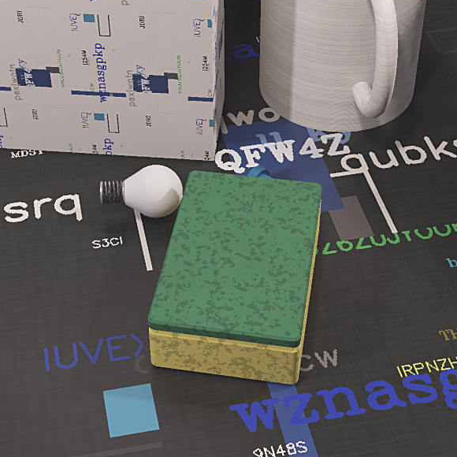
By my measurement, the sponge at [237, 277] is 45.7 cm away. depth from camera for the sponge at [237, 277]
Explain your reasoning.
Distance from the camera = 45.7 cm, as given
No estimate is needed, so the answer is 45.7 cm.
